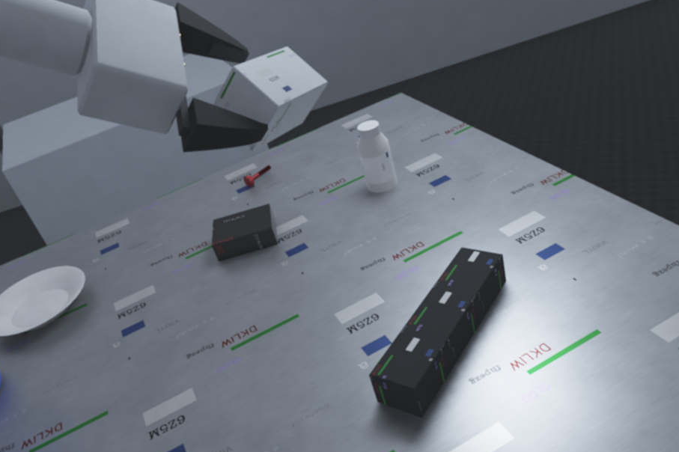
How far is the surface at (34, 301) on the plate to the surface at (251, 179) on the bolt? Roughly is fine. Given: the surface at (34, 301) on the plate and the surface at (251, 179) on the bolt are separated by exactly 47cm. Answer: 47cm
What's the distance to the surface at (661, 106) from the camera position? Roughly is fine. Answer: 352cm
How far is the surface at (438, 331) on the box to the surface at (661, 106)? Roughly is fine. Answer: 329cm
